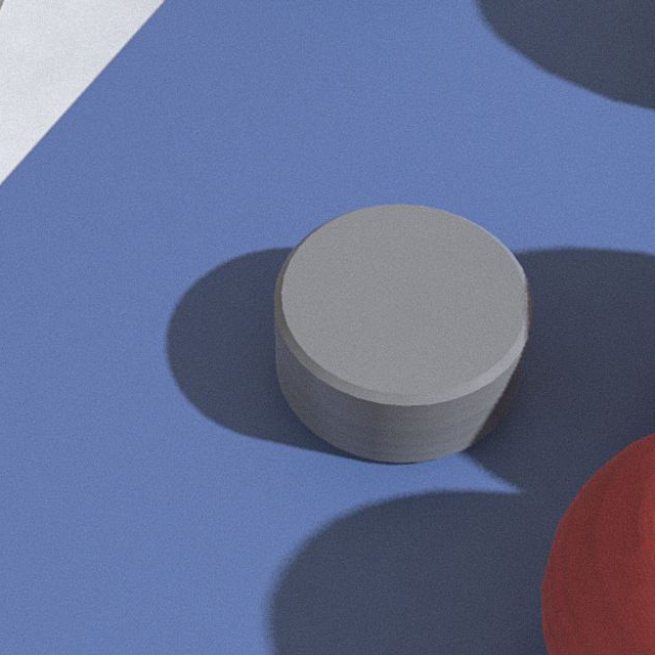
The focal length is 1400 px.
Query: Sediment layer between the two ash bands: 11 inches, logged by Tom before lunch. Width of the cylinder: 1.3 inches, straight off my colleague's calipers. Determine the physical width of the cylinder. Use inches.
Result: 1.3 inches.
